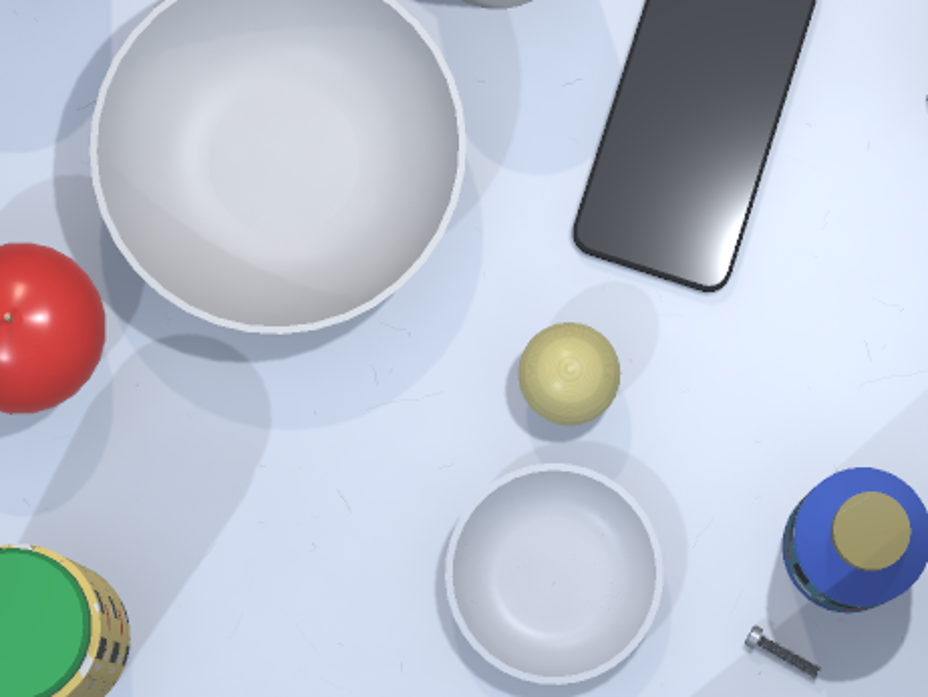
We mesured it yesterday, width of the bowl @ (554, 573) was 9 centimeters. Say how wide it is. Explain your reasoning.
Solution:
Real size ≈ 9.0 cm (given)
No estimate is needed, so the answer is 9.0 cm.
